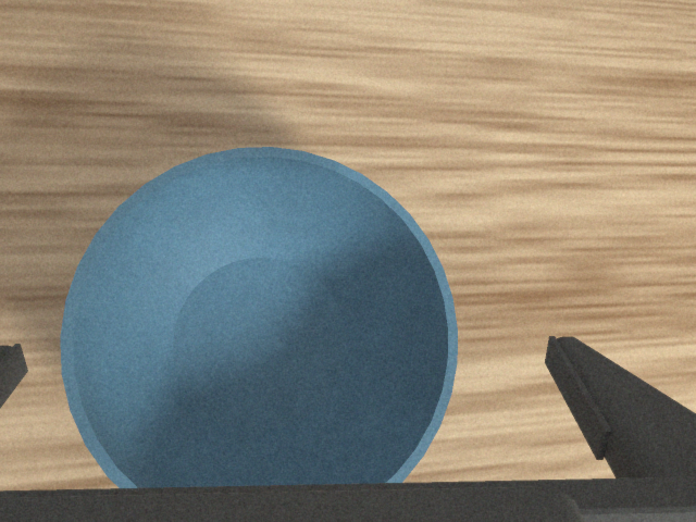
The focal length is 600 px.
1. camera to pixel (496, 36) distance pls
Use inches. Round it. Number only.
10
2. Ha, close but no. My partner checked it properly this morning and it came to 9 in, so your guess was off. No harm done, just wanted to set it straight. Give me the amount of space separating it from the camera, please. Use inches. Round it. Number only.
9
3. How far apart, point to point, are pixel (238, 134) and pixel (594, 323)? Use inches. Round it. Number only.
6
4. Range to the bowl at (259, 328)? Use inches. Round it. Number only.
7
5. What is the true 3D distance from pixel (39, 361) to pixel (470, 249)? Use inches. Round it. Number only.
6
